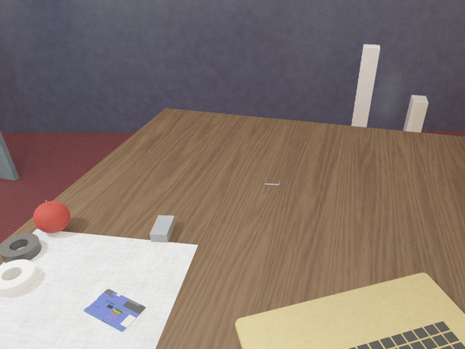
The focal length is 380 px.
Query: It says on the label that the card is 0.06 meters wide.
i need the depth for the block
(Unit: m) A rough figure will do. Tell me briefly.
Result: That's 0.86 meters.
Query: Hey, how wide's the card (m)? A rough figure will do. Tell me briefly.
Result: Using the given value, 0.06 meters.
